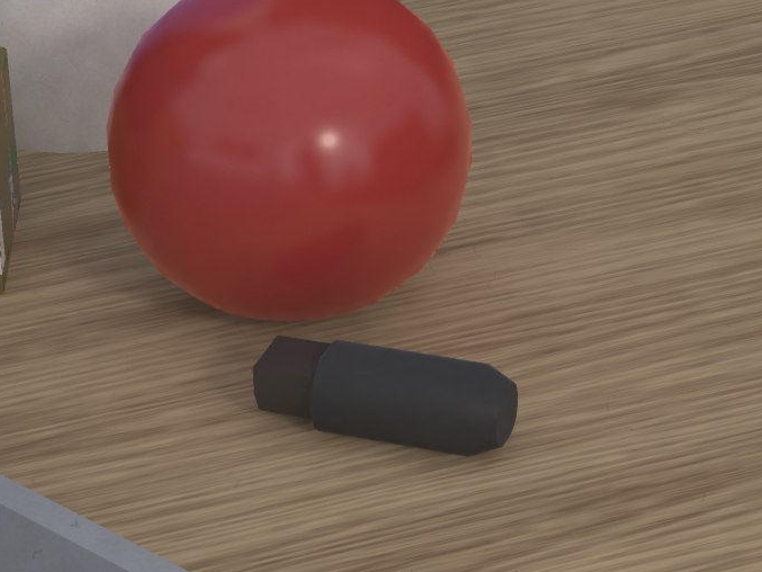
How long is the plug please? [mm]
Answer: approximately 54 mm
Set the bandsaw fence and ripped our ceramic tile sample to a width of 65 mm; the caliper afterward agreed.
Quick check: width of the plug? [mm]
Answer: approximately 19 mm
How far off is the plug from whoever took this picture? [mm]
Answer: approximately 631 mm
